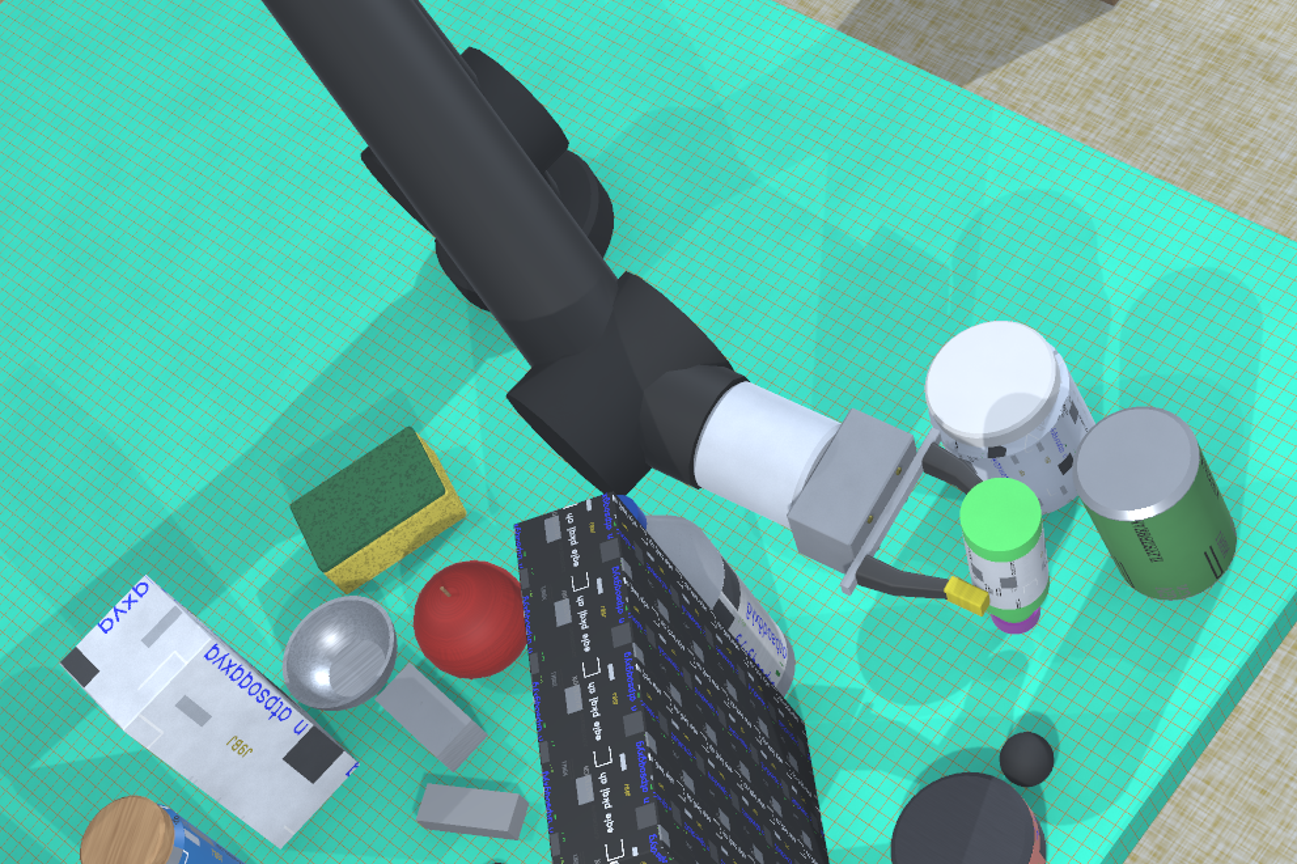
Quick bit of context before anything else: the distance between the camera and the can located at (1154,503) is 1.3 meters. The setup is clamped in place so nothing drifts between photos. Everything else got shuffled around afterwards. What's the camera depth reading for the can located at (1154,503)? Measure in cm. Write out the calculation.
Depth: about 130.0 cm (your figure)
No estimate is needed, so the answer is 130.0 cm.
